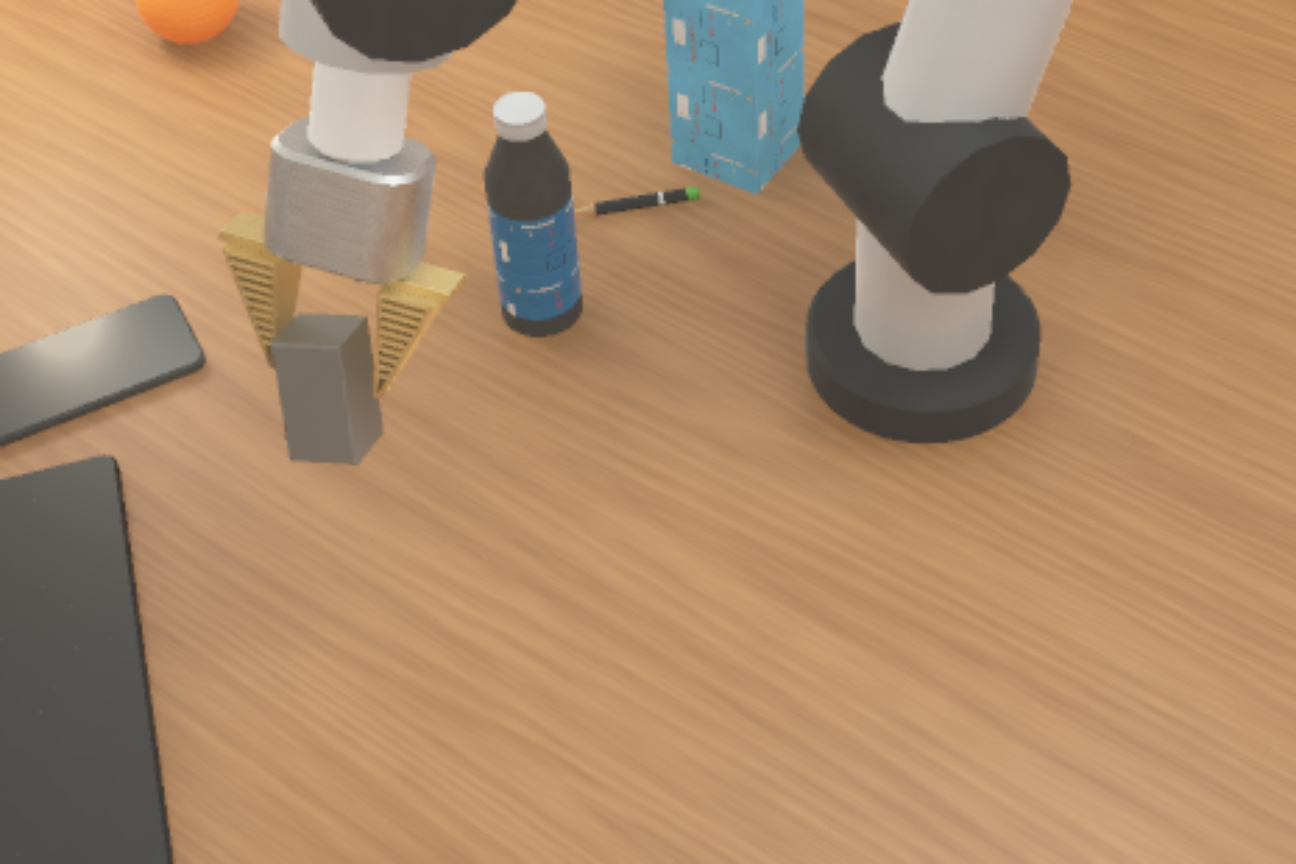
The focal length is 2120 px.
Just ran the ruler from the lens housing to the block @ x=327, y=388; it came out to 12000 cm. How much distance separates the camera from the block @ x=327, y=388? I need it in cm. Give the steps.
12000 cm can't be right, so I'll go by the picture.
True span ≈ 4.5 cm
Endpoints: (281, 395), (372, 382)
Apparent span = √((372 - 281)² + (395 - 382)²) = 92 px
Depth = focal length × true span / apparent span = 2120 × 4.5 / 92 = 103.7 cm
